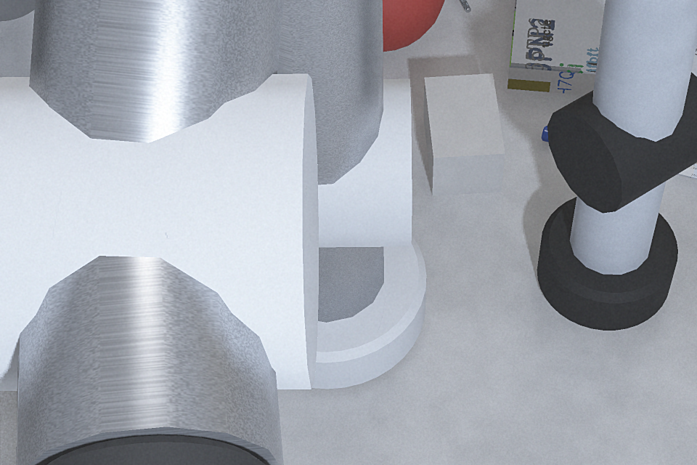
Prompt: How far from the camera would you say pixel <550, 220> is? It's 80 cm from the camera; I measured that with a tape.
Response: 80 cm.

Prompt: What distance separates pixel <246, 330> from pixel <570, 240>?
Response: About 46.7 cm.

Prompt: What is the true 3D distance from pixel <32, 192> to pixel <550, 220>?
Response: About 49.4 cm.

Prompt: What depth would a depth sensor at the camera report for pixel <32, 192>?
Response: About 34.1 cm.

